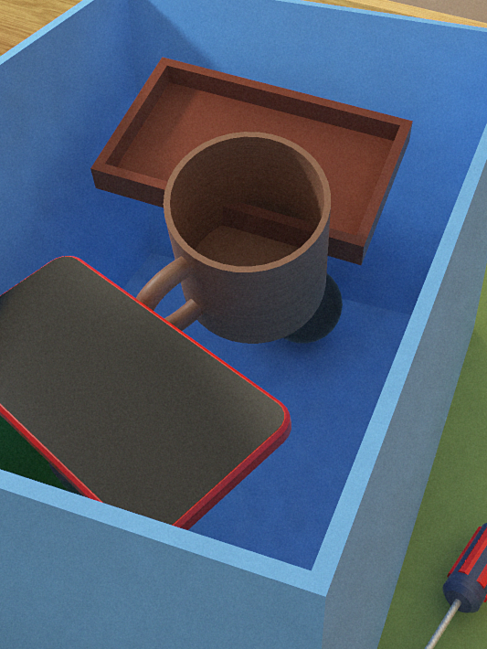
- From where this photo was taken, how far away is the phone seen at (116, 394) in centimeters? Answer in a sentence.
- The depth is 36 cm.
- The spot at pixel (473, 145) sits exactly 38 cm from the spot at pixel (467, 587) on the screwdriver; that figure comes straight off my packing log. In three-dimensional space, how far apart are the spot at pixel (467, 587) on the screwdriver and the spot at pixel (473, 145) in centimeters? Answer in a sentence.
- I'll go with the given 38 cm.
